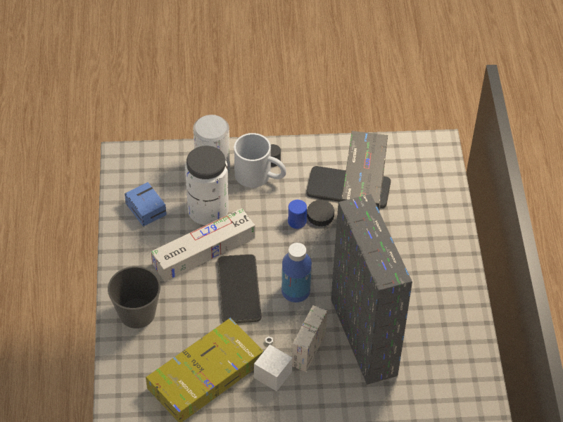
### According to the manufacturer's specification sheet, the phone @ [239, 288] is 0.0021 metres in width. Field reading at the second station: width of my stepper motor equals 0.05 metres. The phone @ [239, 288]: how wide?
About 0.07 metres, going by the photo. Is 0.0021 metres a typo?

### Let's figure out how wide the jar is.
0.07 metres

